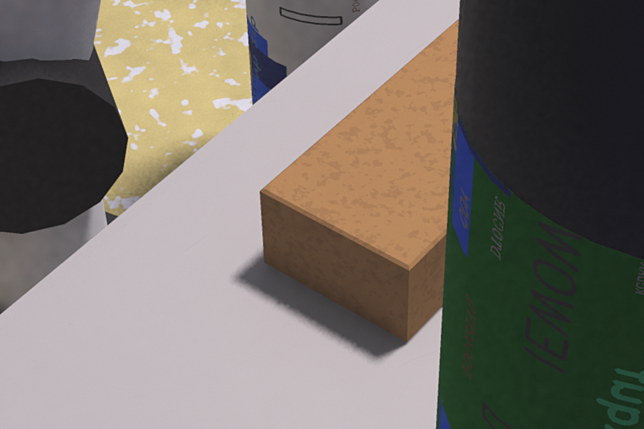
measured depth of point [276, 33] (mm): 631
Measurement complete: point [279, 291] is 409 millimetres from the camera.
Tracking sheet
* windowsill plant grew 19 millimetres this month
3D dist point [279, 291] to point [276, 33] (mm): 241
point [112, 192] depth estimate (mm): 738
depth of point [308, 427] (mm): 376
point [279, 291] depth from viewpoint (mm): 409
